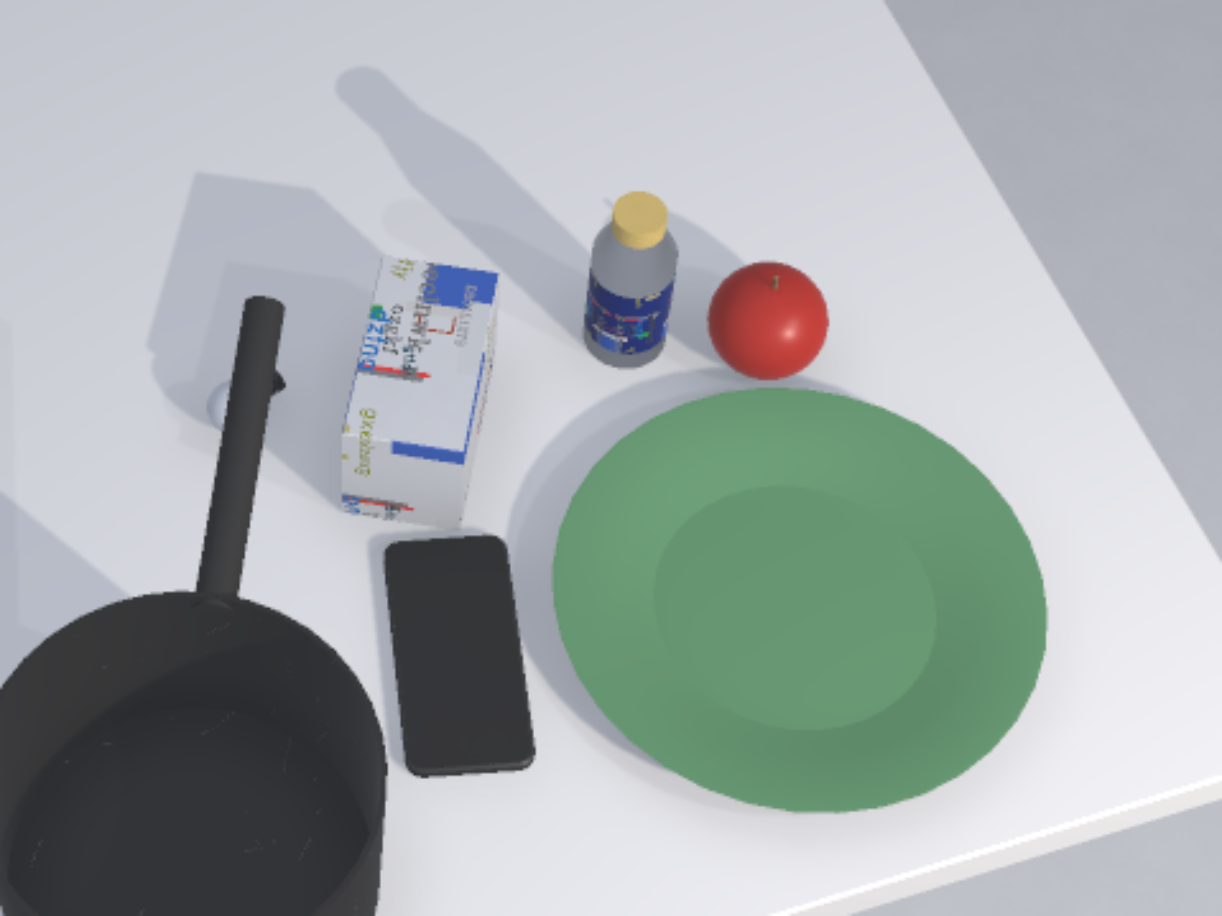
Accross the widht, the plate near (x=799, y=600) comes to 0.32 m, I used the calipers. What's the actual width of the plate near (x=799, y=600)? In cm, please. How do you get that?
True size ≈ 32.0 cm (given)
No estimate is needed, so the answer is 32.0 cm.
